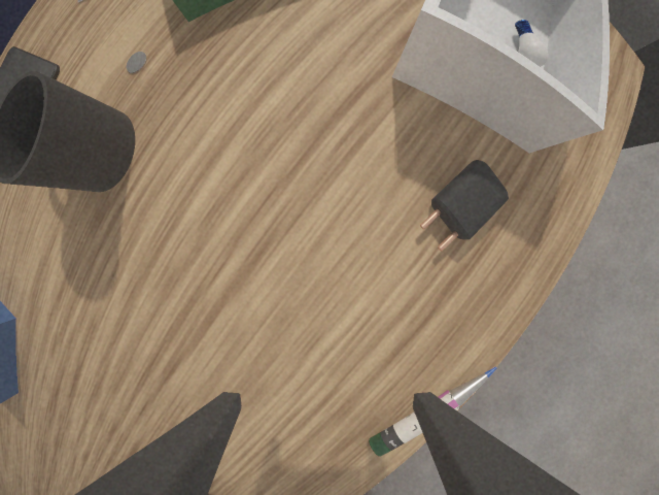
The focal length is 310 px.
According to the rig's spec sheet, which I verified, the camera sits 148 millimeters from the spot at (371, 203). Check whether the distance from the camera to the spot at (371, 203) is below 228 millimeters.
Yes.
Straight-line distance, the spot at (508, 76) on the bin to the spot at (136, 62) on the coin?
It comes to 196 millimeters.
